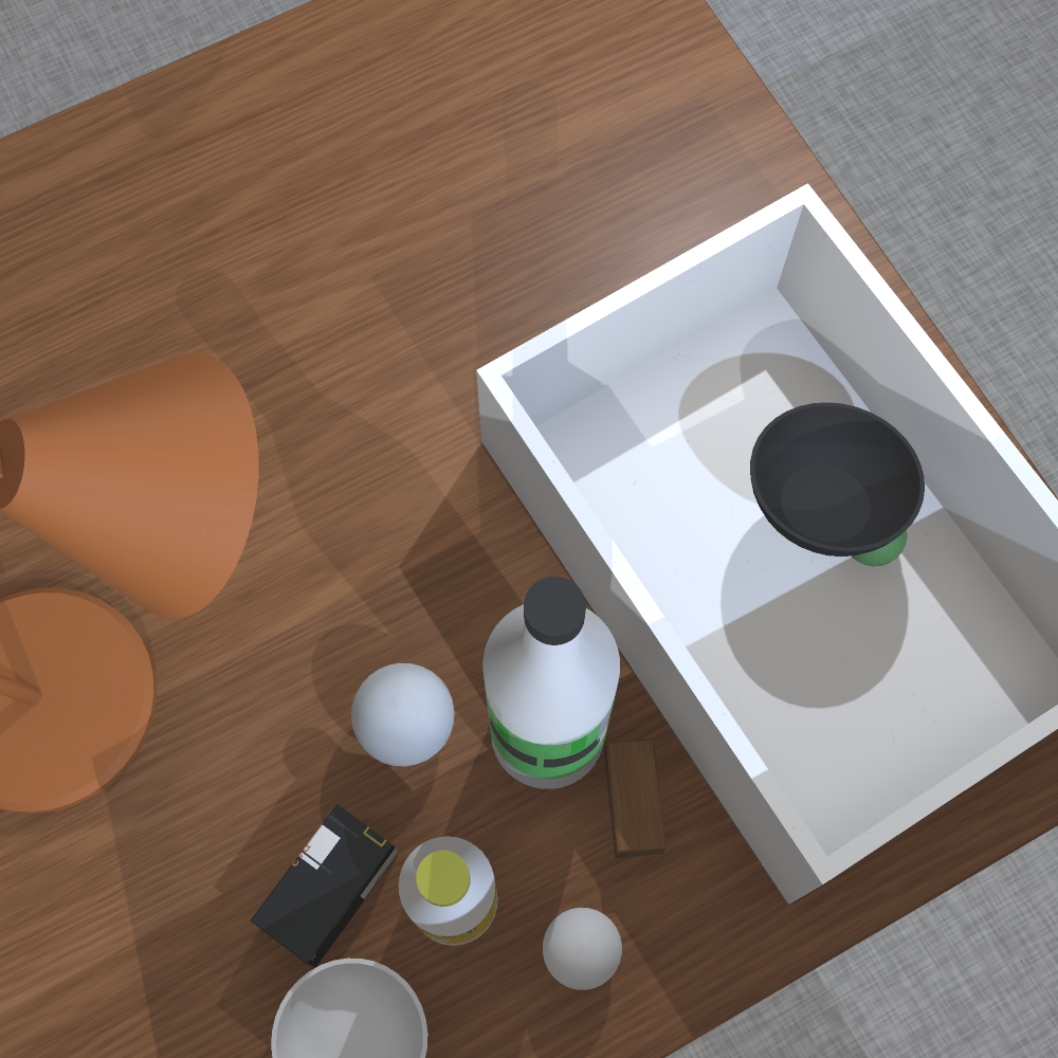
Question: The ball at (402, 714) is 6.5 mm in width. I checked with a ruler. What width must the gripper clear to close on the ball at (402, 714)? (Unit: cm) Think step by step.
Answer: 6.5 mm can't be right, so I'll go by the picture.
Distance from the camera ~ 96.2 cm
Edge pixels: (351, 714), (453, 714)
Apparent span = 453 - 351 = 102 px
Focal length ~ 1510 px
Actual span = distance from the camera * apparent span / focal length = 96.2 * 102 / 1510 = 6.5 cm
